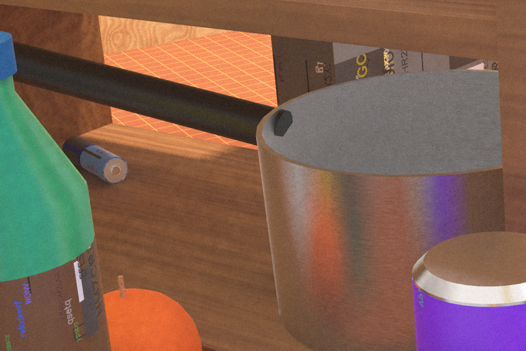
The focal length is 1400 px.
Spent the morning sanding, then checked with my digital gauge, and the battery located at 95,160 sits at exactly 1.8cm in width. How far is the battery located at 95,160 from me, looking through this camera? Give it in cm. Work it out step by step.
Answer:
True size ≈ 1.8 cm, as given
Opposite edges: (88, 171), (100, 147)
Size in pixels = √((100 − 88)² + (171 − 147)²) = 27 px
Depth = focal length × true size ÷ size in pixels = 1400 × 1.8 ÷ 27 = 93.3 cm
